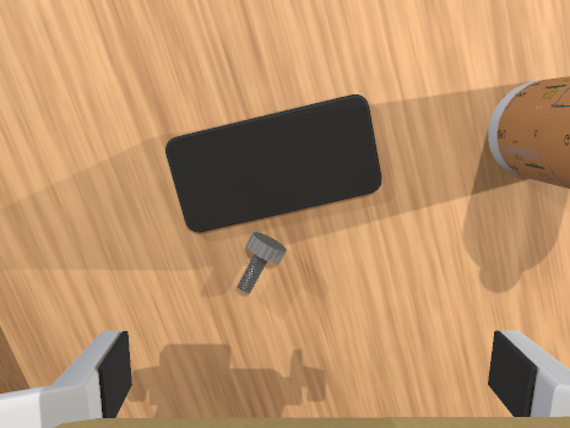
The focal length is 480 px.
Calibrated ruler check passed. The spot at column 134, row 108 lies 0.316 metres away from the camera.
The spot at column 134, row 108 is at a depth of 0.316 metres.
